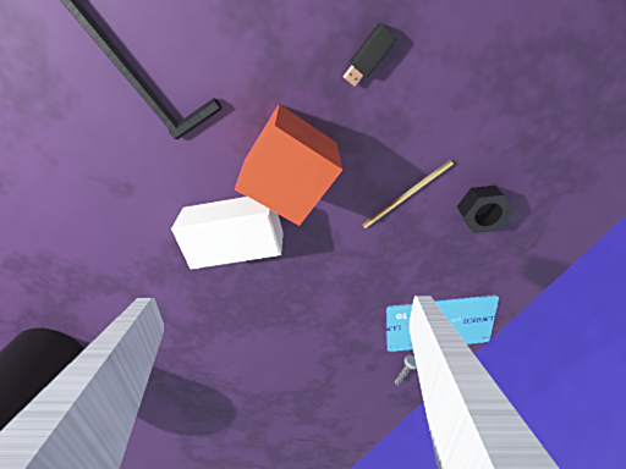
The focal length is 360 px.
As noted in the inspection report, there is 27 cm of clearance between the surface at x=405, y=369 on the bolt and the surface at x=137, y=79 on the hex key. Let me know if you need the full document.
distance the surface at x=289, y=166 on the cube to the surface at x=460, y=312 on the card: 18 cm
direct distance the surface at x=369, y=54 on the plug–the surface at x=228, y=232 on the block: 11.2 cm
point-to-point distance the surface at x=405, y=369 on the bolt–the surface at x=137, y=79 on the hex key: 27 cm
